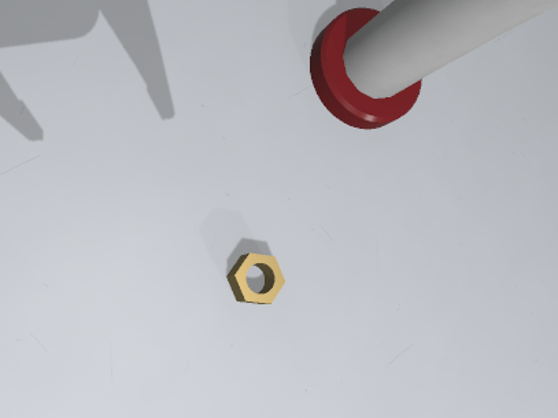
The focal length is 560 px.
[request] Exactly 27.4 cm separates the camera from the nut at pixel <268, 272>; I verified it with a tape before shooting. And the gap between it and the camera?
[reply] The answer is 27.4 cm.
